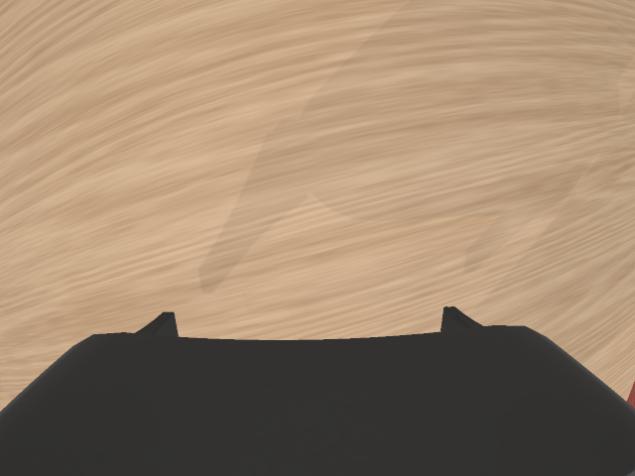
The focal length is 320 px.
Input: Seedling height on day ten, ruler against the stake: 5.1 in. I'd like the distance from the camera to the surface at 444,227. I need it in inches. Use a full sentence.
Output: In camera coordinates, the surface at 444,227 has a depth of 4.7 in.
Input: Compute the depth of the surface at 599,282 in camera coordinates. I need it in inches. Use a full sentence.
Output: The z-distance from the camera to the surface at 599,282 is 5.3 in.
